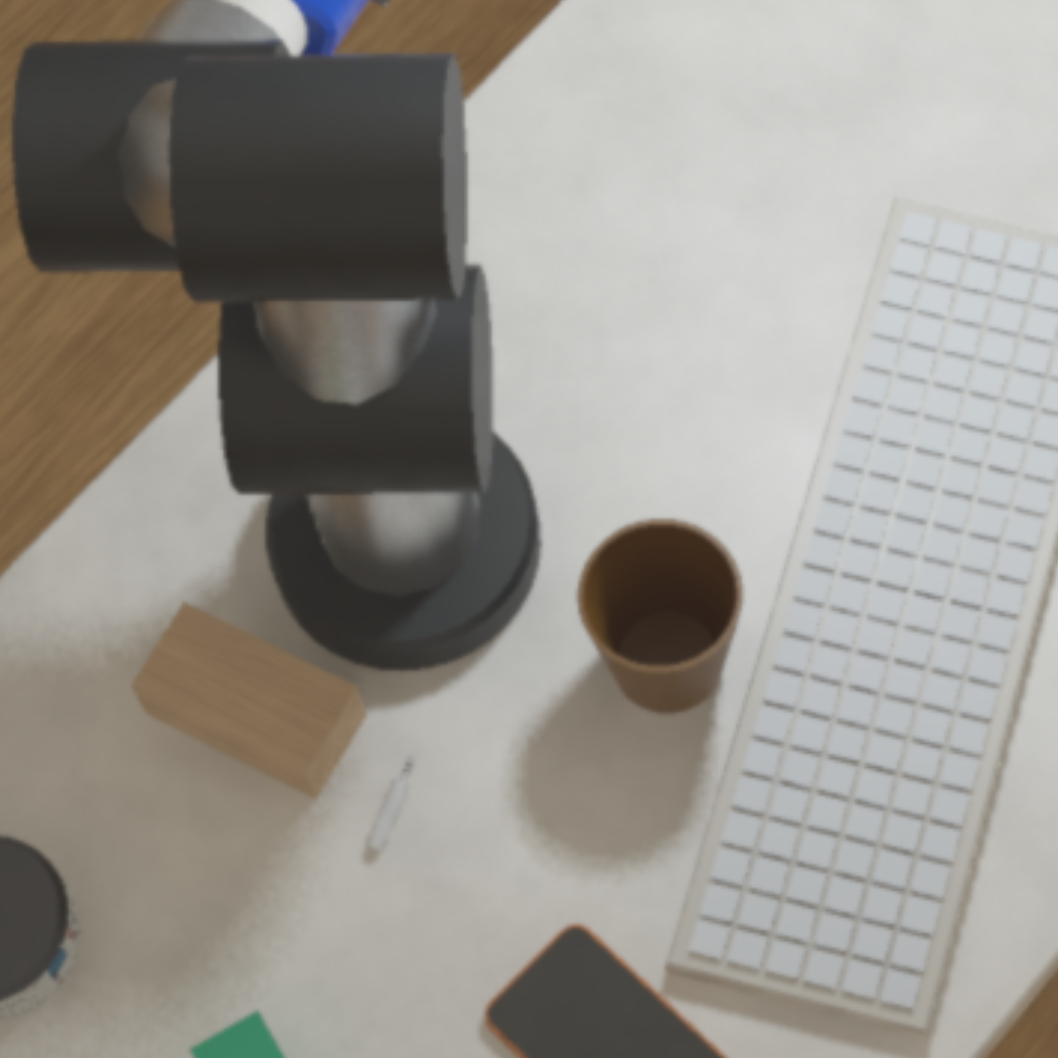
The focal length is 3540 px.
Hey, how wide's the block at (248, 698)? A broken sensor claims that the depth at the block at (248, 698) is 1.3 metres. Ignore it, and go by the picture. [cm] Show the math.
Depth ≈ 172.2 cm
Endpoints: (224, 748), (275, 647)
Apparent span = √((275 − 224)² + (748 − 647)²) = 113 px
True span = depth × apparent span ÷ focal length = 172.2 × 113 ÷ 3540 = 5.5 cm
